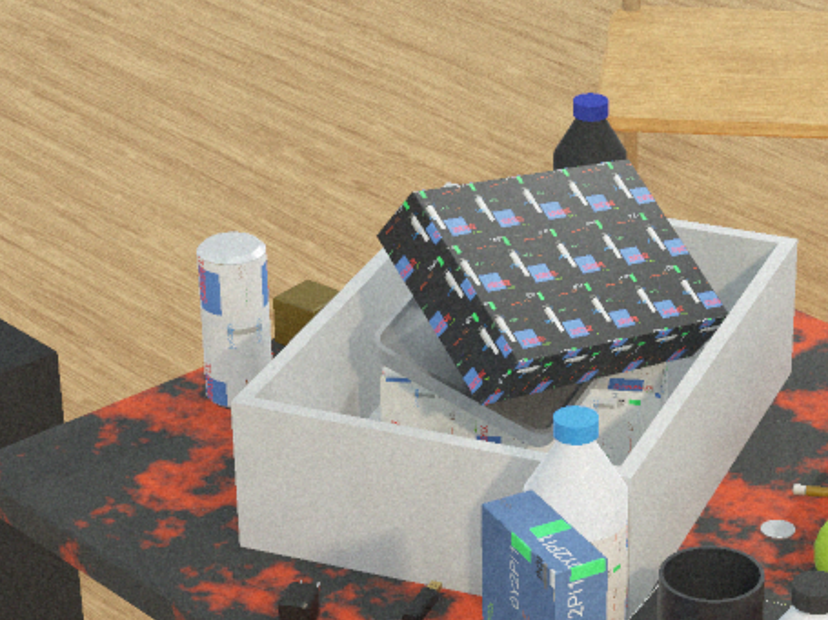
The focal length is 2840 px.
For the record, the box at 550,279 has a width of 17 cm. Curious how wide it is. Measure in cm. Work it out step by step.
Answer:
Real size: about 17.0 cm (as stated)
There's nothing to calculate: the width is 17.0 cm.
